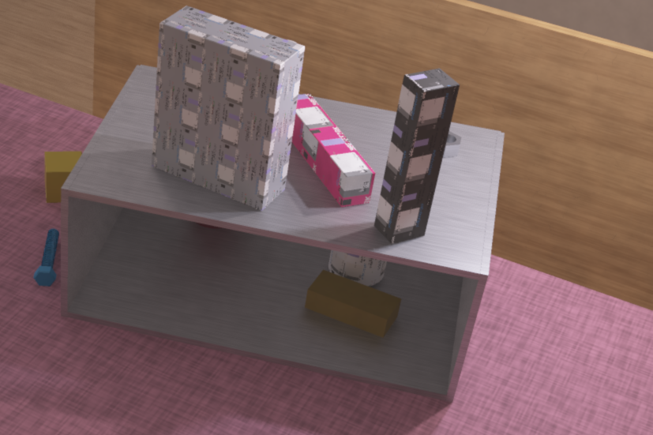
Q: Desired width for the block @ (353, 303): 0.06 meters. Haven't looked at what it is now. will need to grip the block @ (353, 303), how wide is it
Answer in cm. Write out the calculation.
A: Depth ≈ 156.4 cm
Endpoints: (345, 322), (359, 283)
Apparent size = √((359 - 345)² + (322 - 283)²) = 41 px
Focal length ≈ 1240 px
Physical size = depth · apparent size / focal length = 156.4 · 41 / 1240 = 5.2 cm
